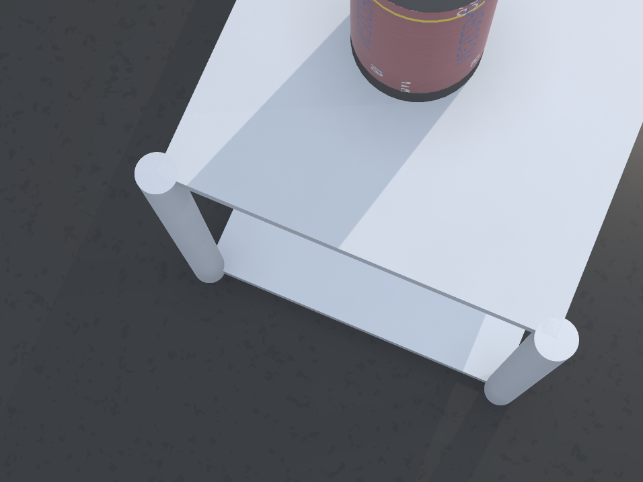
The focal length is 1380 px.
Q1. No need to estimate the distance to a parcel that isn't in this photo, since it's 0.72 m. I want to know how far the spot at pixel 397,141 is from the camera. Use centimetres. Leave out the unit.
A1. 68.6

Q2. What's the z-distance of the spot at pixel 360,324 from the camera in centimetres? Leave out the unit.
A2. 92

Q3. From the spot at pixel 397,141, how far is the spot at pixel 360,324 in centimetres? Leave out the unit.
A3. 25.7

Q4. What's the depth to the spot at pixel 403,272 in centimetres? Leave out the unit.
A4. 67.2

